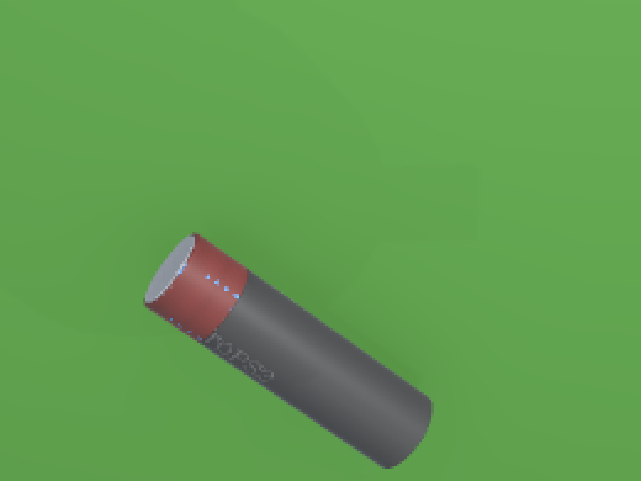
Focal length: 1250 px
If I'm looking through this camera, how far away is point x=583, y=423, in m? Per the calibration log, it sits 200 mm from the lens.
0.2m
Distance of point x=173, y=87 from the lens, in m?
0.174m
